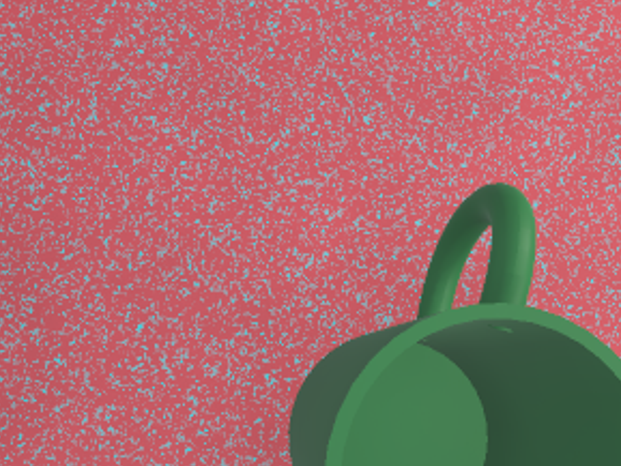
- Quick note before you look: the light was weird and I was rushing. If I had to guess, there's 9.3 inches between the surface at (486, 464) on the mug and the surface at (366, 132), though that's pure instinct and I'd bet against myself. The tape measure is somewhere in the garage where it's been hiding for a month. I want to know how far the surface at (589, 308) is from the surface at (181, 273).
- I get 5.5 inches.
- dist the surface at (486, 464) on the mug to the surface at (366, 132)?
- About 4.7 inches, straight-line.
